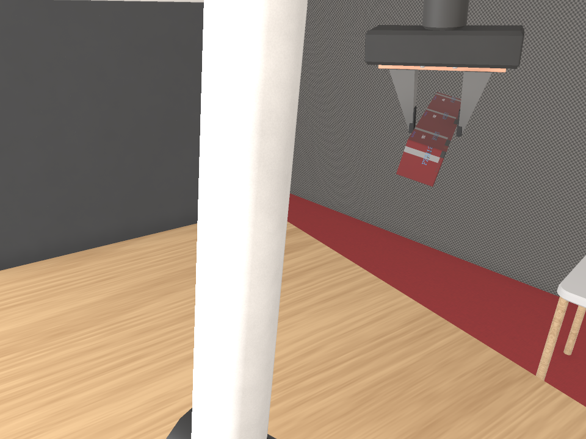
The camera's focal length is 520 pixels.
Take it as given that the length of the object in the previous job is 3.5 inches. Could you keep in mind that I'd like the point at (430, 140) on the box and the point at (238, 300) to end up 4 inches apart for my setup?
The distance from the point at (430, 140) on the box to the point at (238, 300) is 12 inches.
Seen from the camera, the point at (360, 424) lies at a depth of 21 inches.
